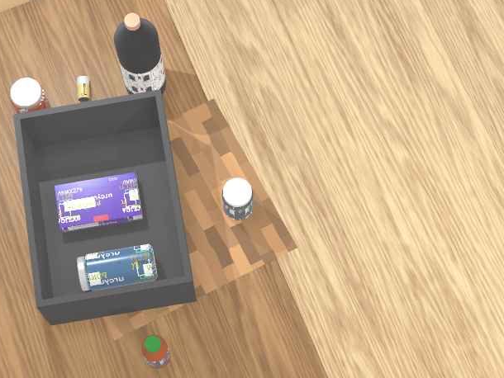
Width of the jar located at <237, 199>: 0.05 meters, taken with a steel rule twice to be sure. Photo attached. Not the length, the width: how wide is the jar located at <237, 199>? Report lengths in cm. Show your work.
Actual size ≈ 5.0 cm (from the question)
There's nothing to calculate: the width is 5.0 cm.
